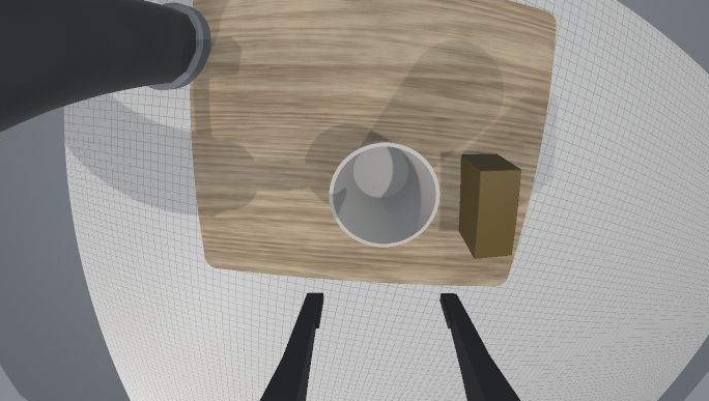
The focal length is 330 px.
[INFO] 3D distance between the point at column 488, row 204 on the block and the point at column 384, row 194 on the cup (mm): 105
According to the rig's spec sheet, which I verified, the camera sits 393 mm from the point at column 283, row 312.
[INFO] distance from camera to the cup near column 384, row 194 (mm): 328
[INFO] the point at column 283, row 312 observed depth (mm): 393
